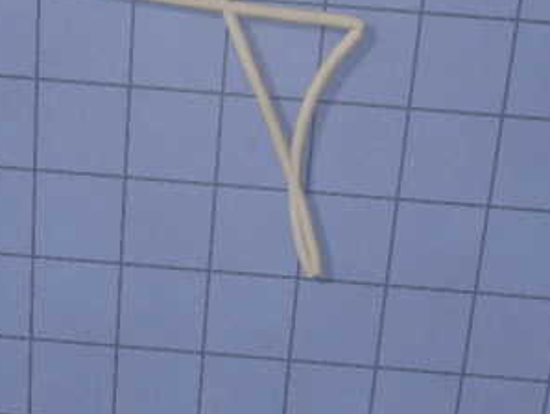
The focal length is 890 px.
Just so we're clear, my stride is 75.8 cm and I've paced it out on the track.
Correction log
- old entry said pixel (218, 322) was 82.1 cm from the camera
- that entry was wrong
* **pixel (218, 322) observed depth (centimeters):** 43.9
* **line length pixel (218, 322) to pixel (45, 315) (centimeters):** 8.7
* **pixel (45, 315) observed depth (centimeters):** 43.6
